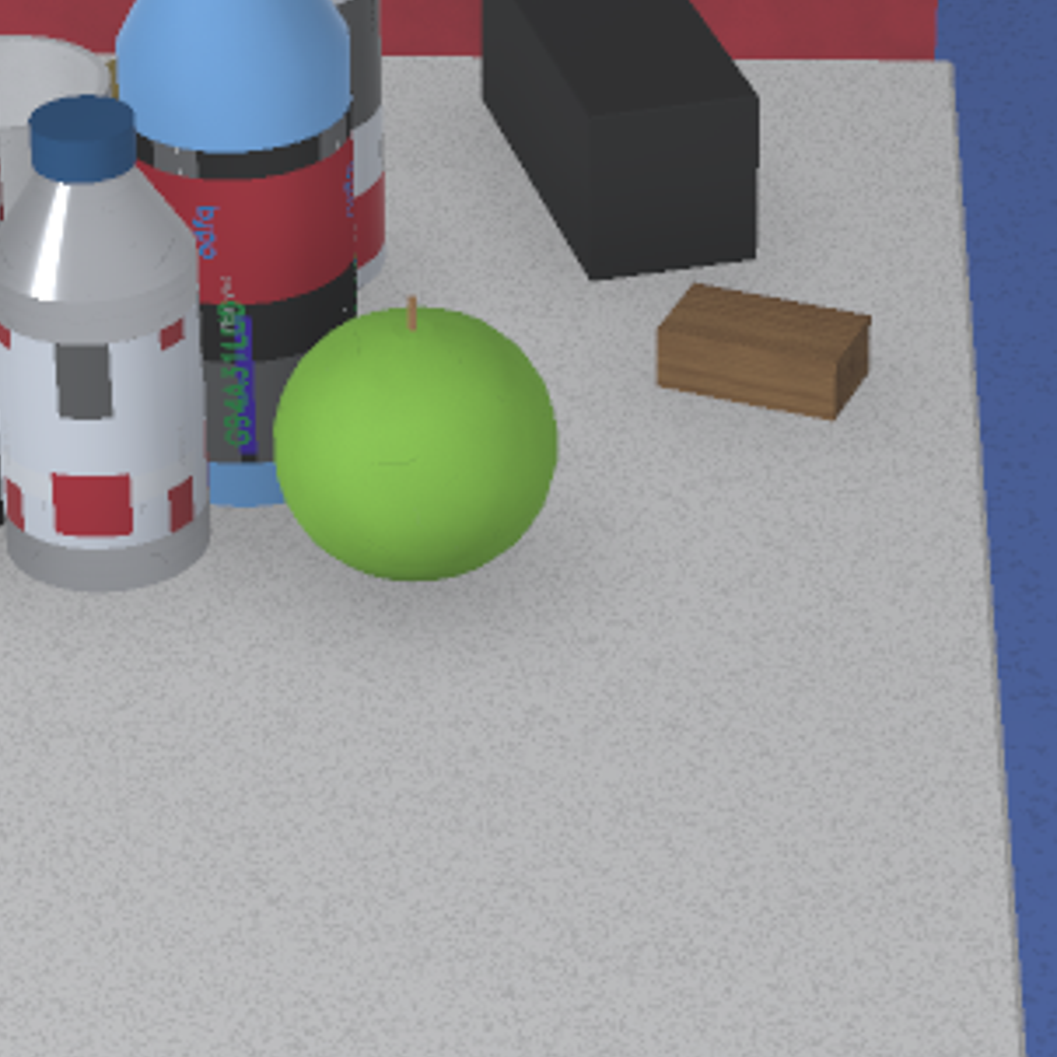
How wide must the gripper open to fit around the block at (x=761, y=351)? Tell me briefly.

That'd be about 0.03 m.

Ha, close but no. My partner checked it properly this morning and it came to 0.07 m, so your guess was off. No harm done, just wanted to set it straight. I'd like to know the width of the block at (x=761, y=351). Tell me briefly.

It's 0.07 m, as stated.

